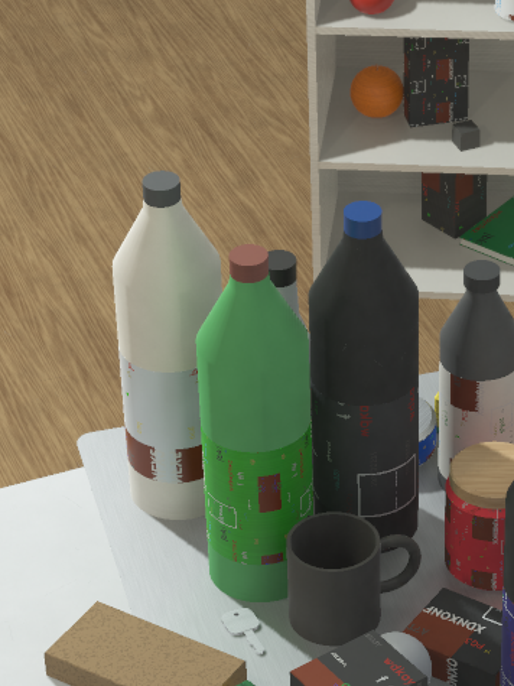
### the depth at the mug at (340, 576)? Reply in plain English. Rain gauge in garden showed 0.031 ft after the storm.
Depth: 7 ft.

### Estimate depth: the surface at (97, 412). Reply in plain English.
Somewhere near 12.5 ft.

